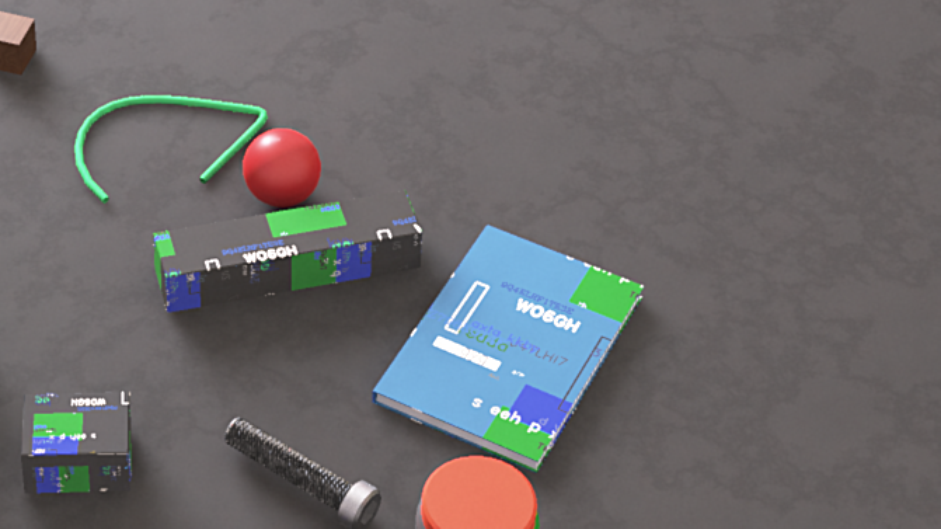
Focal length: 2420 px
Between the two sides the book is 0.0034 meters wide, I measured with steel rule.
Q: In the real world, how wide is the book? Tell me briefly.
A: That 0.0034 meters doesn't fit this picture. I'd estimate 0.12 meters.
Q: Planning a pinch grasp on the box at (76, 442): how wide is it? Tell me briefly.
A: I'd put it at 0.07 meters.
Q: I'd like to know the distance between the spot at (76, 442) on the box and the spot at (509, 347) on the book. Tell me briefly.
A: Straight line: 0.31 meters.
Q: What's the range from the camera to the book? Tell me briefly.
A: Around 1.65 meters.
